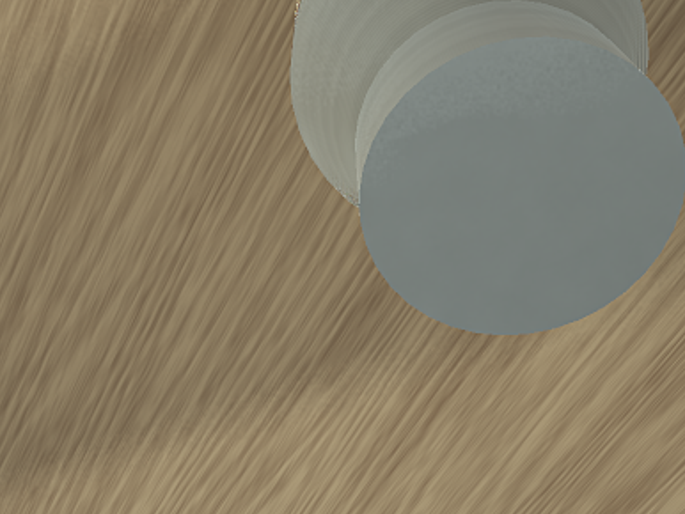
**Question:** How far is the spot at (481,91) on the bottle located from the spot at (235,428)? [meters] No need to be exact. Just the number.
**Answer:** 0.18

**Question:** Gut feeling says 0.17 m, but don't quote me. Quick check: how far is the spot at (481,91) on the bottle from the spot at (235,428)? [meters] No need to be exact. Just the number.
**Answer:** 0.18

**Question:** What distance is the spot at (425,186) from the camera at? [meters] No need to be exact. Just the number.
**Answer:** 0.08

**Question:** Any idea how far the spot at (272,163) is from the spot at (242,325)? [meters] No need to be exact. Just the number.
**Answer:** 0.04

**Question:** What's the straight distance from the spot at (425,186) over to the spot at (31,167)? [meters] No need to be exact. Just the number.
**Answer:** 0.14

